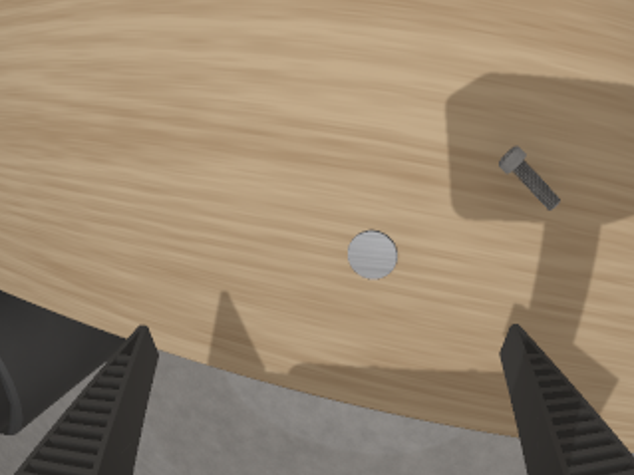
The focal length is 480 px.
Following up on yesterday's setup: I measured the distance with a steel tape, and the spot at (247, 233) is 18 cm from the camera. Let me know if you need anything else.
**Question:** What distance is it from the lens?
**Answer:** 18 cm

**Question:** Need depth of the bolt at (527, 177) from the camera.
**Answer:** approximately 14 cm

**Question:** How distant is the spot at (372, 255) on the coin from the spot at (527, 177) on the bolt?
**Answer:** approximately 6 cm

